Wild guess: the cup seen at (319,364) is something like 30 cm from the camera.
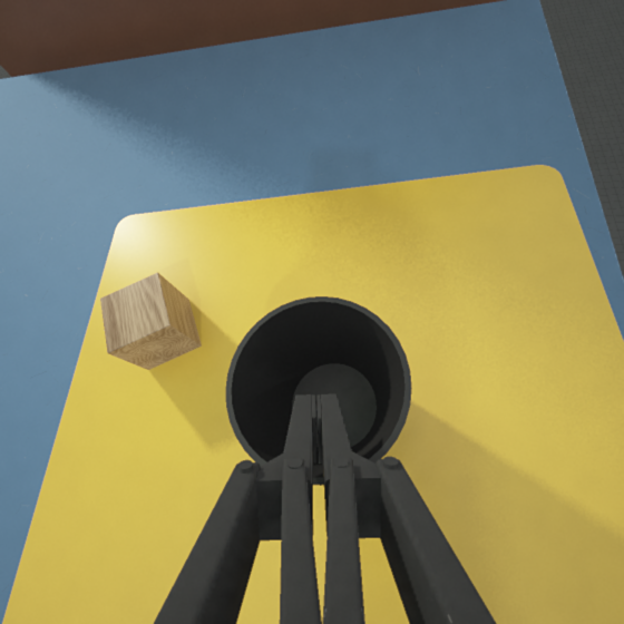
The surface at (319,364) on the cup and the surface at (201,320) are 10.6 cm apart.
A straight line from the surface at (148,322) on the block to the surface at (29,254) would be 21.6 cm long.
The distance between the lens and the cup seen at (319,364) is 24 cm.
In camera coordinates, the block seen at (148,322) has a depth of 23.2 cm.
